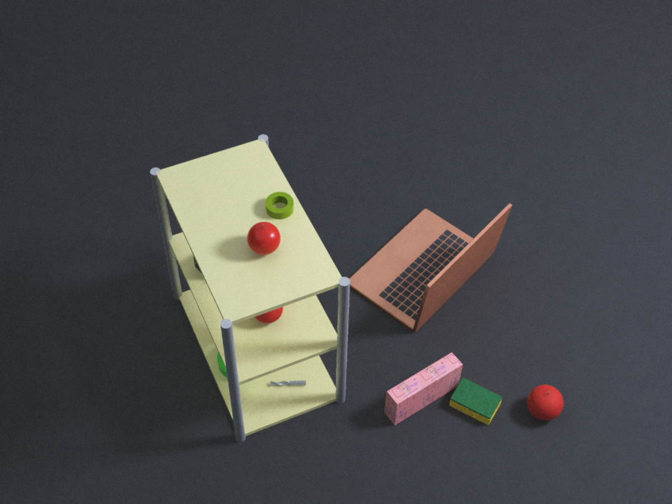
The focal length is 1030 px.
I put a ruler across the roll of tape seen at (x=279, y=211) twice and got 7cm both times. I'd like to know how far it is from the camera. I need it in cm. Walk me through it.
True span = 7.0 cm (your figure)
Opposite edges: (265, 205), (293, 205)
Apparent span = 293 − 265 = 28 px
Depth = focal length × true span / apparent span = 1030 × 7.0 / 28 = 257.5 cm
